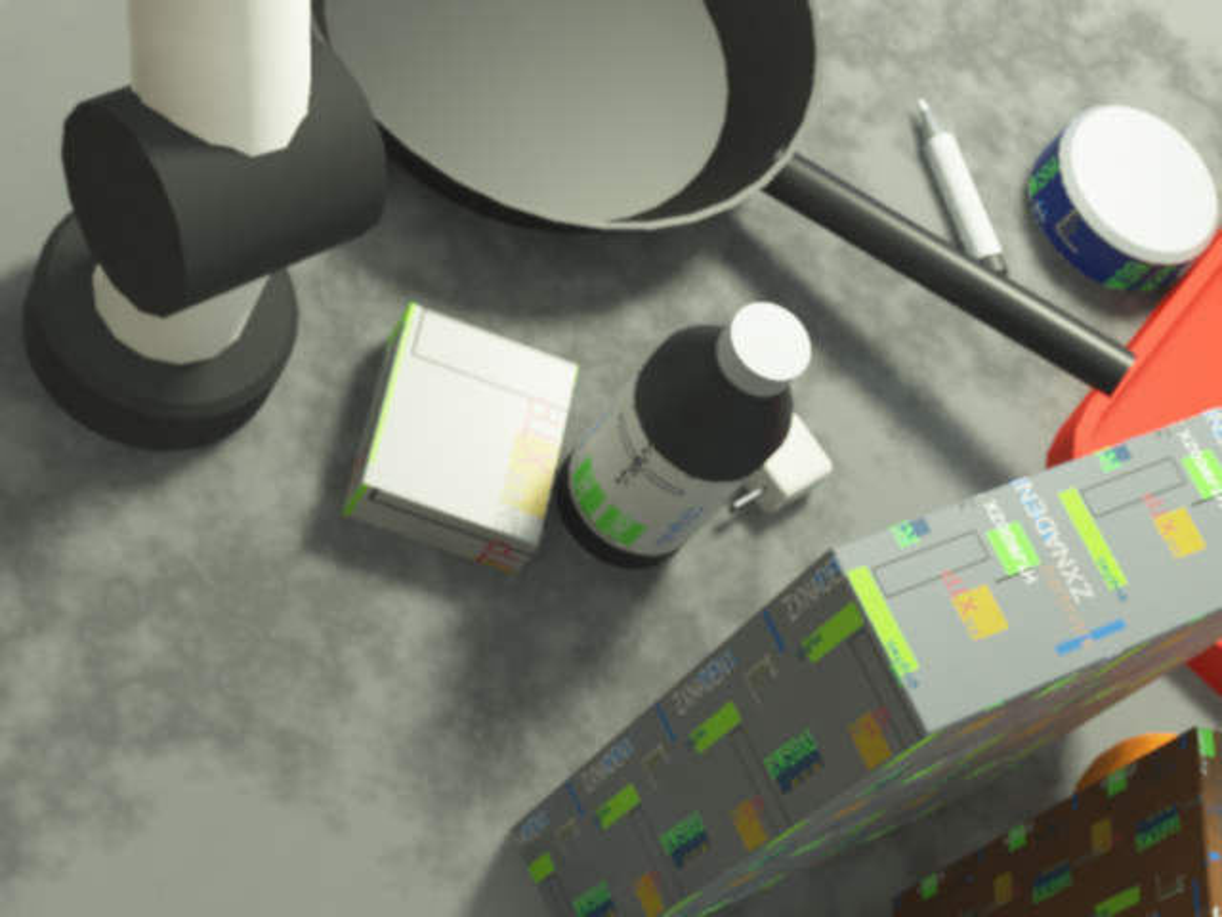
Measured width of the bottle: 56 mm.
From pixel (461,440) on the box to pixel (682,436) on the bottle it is 94 mm.
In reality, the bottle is 56 mm wide.
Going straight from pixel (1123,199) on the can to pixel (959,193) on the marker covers 75 mm.
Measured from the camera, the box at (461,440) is 855 mm away.
